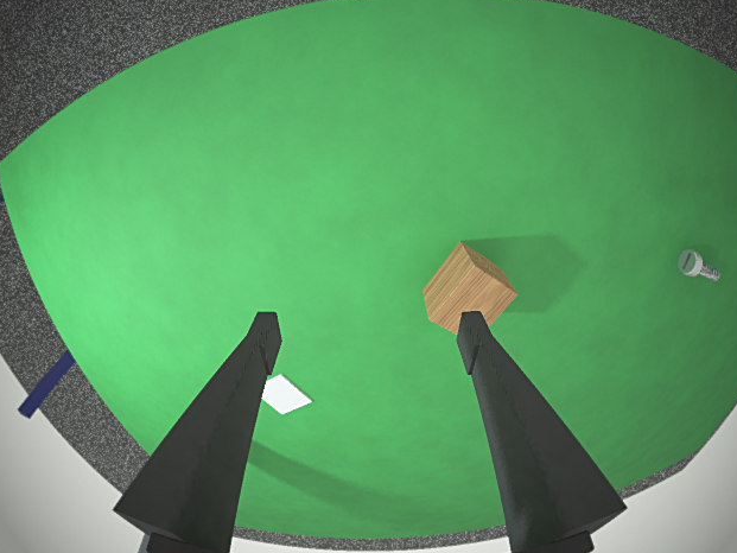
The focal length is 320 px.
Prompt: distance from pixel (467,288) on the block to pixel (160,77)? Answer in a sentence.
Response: The straight-line distance between pixel (467,288) on the block and pixel (160,77) is 305 millimetres.

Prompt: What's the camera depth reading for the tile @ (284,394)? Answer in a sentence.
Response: The camera sees the tile @ (284,394) at a depth of 352 millimetres.

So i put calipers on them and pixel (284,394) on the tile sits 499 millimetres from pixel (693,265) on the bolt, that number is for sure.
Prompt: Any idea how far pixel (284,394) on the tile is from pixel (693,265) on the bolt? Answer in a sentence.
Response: A straight line from pixel (284,394) on the tile to pixel (693,265) on the bolt would be 499 millimetres long.

